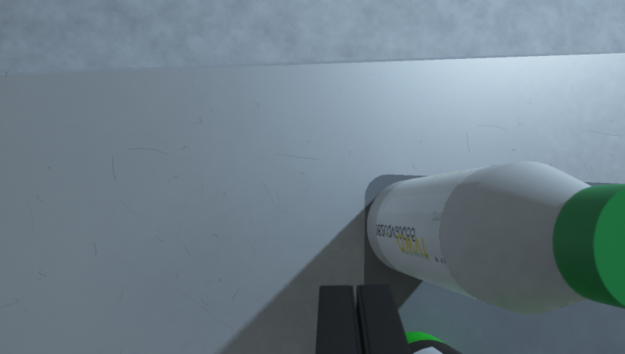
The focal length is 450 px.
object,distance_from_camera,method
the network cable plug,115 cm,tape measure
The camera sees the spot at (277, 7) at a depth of 104 cm.
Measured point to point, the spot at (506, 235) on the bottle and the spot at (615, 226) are 3 cm apart.
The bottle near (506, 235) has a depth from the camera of 13 cm.
